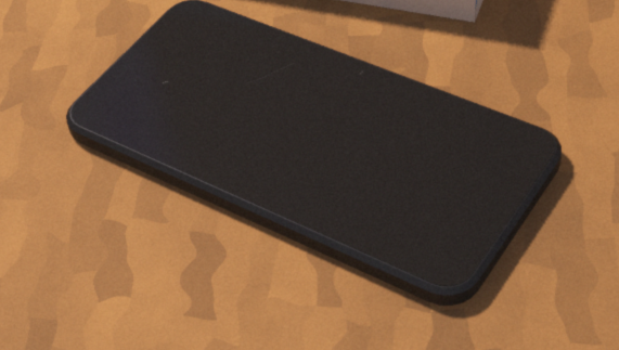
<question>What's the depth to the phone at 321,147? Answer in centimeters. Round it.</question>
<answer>~40 cm</answer>
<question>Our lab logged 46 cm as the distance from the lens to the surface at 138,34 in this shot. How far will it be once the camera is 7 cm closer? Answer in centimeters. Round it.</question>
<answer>39 cm</answer>
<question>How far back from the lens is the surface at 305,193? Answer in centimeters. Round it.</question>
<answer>~39 cm</answer>
